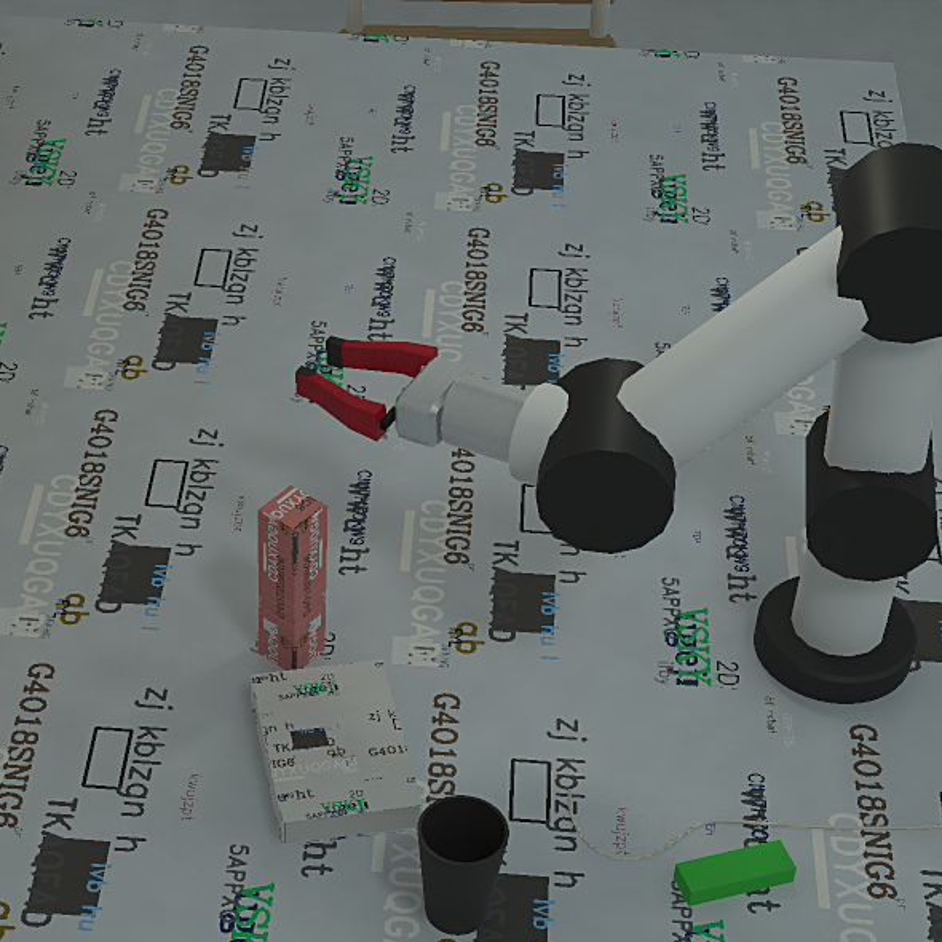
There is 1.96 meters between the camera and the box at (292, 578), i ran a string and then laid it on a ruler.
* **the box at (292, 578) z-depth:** 1.96 meters.
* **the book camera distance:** 1.93 meters.
